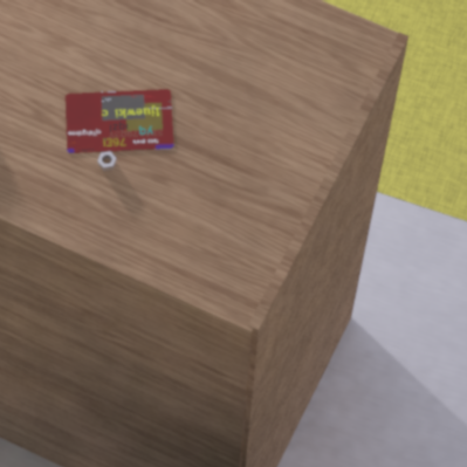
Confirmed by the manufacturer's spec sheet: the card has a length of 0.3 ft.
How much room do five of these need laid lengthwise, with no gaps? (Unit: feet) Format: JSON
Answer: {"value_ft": 1.5}
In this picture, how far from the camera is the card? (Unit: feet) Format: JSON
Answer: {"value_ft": 5.9}
